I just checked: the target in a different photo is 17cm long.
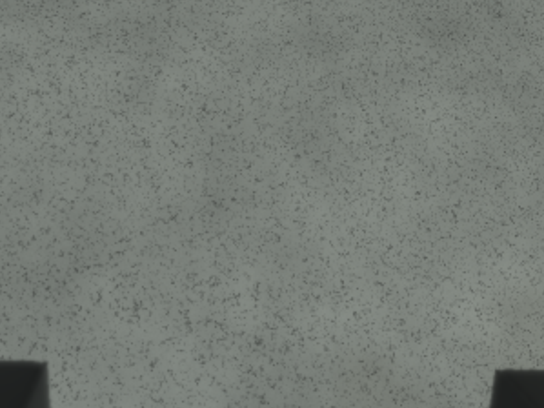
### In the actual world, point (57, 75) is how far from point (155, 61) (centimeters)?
4cm

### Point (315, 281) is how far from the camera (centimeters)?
26cm

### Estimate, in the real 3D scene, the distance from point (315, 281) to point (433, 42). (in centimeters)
15cm

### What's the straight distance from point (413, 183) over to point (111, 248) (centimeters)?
14cm

